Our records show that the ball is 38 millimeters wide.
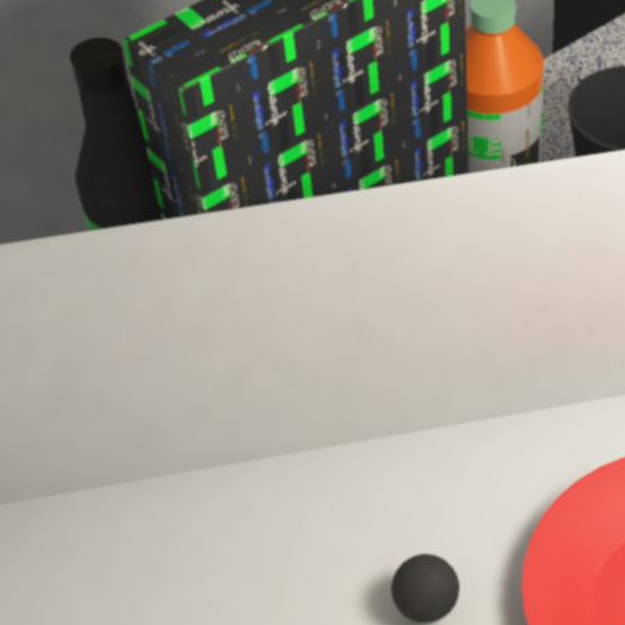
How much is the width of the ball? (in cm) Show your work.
Actual size ≈ 3.8 cm (as stated)
No estimate is needed, so the answer is 3.8 cm.
